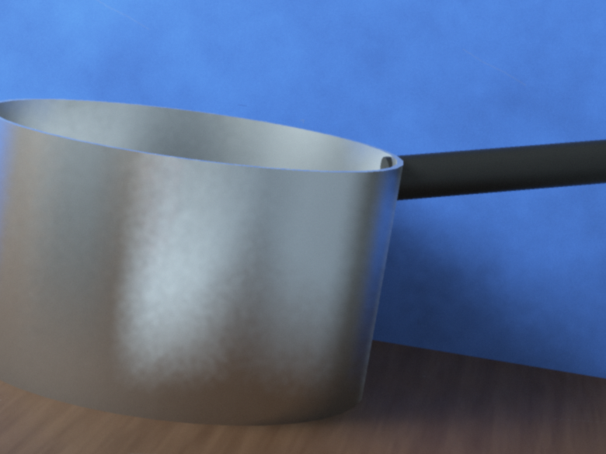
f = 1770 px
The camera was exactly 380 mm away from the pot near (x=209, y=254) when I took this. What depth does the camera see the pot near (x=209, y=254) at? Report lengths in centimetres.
38
